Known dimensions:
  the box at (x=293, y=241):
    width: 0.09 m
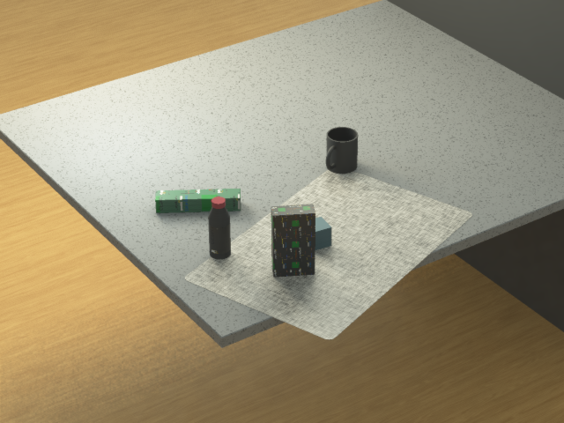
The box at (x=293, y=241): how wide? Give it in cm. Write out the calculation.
Real size ~ 9.0 cm (given)
There's nothing to calculate: the width is 9.0 cm.
